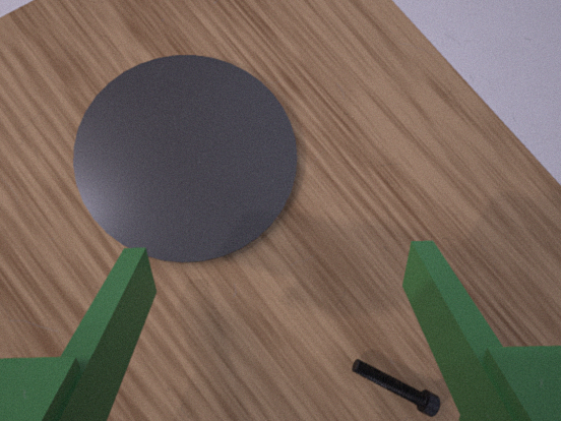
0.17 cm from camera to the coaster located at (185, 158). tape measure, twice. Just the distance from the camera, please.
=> 0.17 cm can't be right. It looks like about 0.17 m.
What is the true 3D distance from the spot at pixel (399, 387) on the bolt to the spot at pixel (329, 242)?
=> ~0.07 m
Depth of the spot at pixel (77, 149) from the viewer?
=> ~0.16 m
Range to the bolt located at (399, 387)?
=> ~0.15 m
